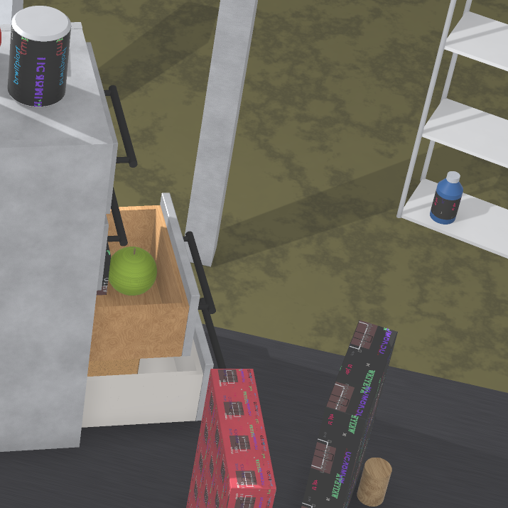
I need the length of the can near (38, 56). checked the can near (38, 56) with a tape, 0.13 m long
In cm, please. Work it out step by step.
True size ≈ 13.0 cm, as given
So the length is 13.0 cm.
